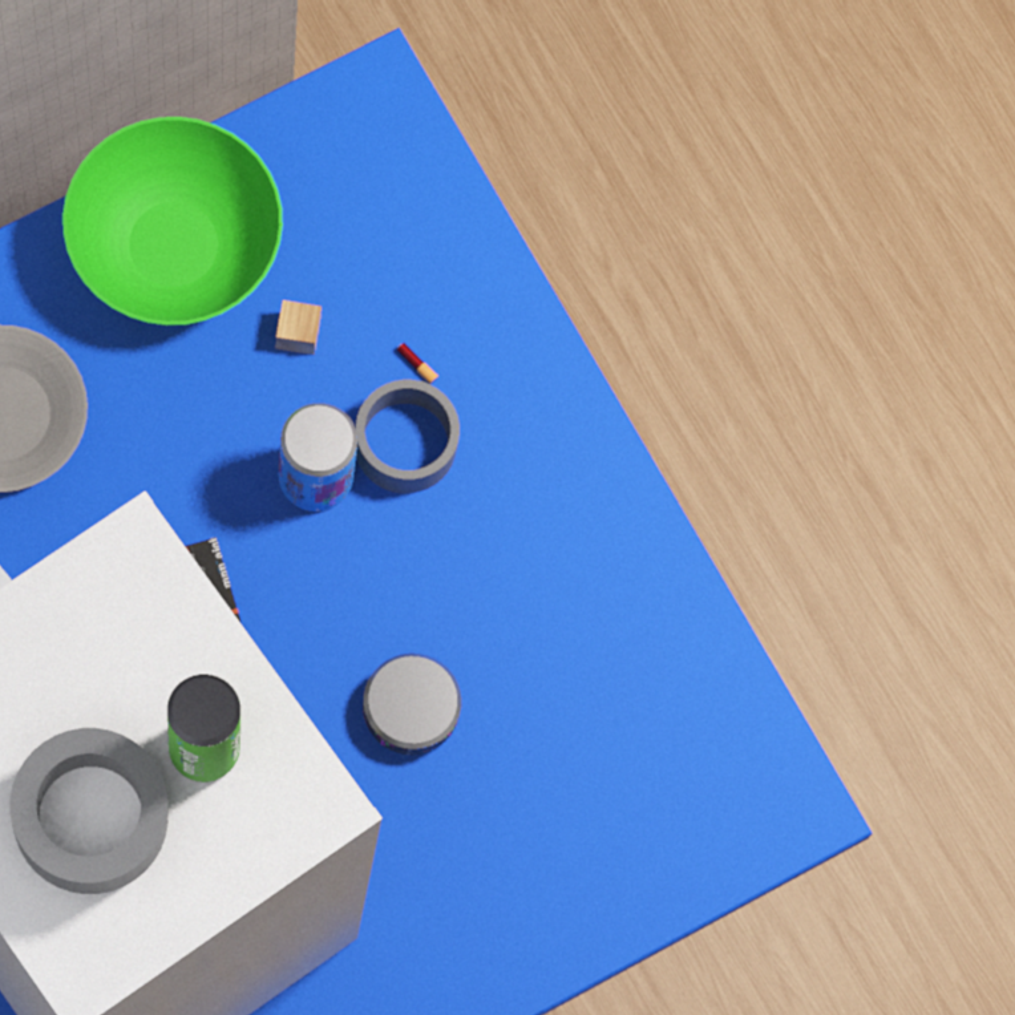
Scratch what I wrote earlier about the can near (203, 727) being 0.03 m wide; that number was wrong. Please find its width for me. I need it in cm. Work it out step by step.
Distance from the camera ≈ 289.3 cm
Endpoints: (168, 728), (239, 728)
Size in the image = 239 − 168 = 71 px
Focal length ≈ 4090 px
Actual size = distance from the camera × size in the image / focal length = 289.3 × 71 / 4090 = 5.0 cm
